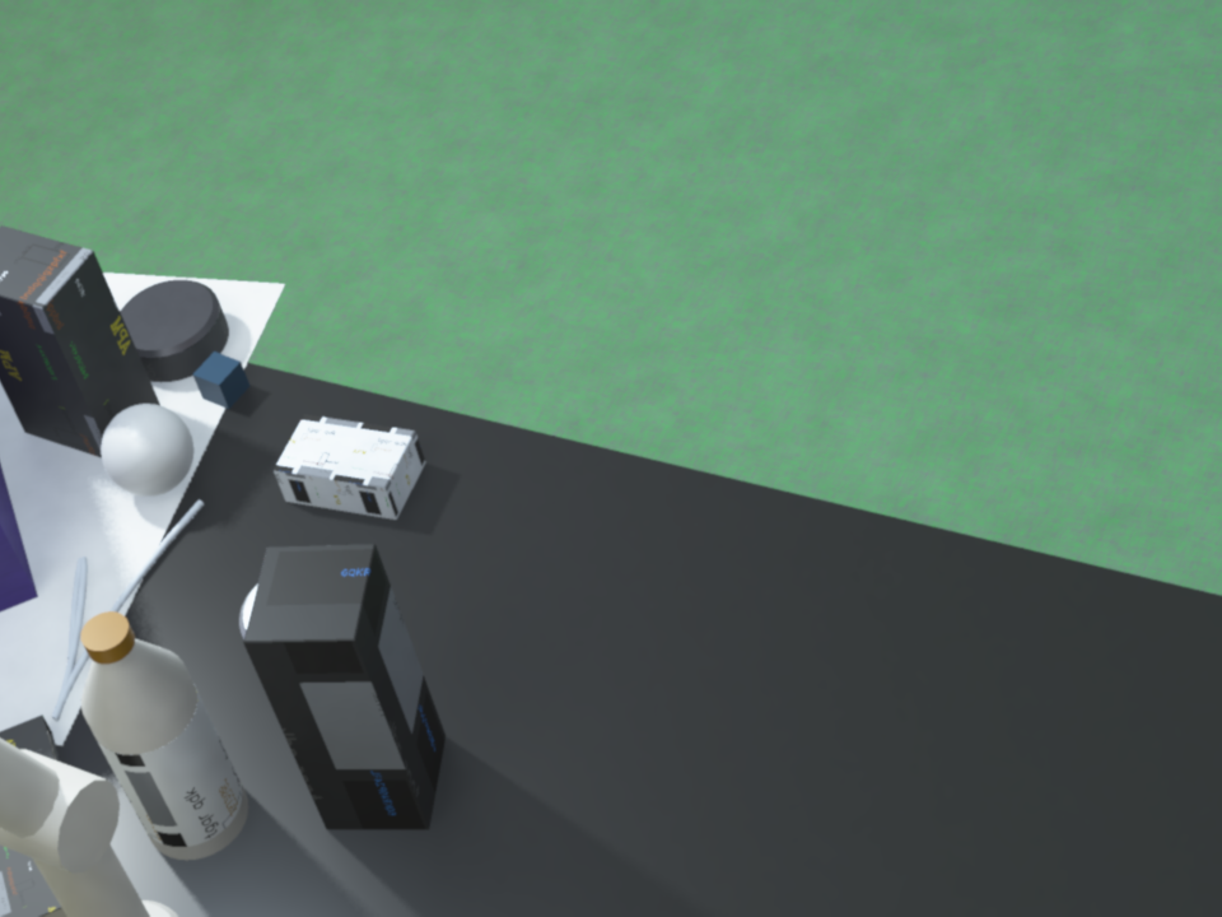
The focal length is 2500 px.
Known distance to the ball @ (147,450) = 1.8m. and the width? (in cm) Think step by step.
Depth ~ 180.0 cm (given)
Endpoints: (114, 417), (179, 482)
Apparent span = sqrt((179 - 114)**2 + (482 - 417)**2) = 92 px
Actual span = depth * apparent span / focal length = 180.0 * 92 / 2500 = 6.6 cm
